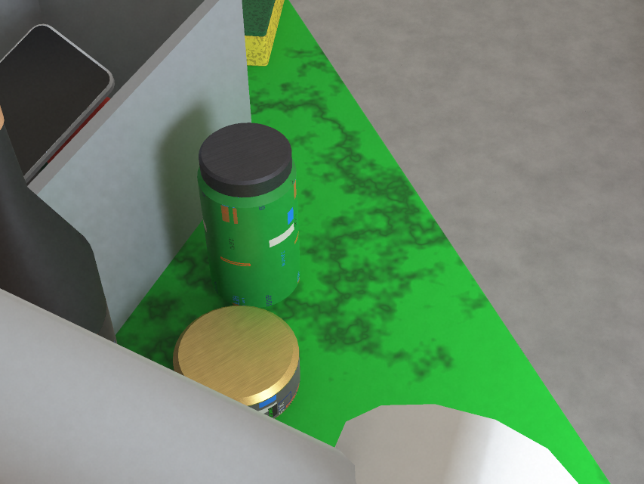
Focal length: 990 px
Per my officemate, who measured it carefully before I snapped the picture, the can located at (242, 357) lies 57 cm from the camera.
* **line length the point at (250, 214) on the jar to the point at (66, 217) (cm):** 10.3
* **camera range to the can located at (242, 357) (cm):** 57
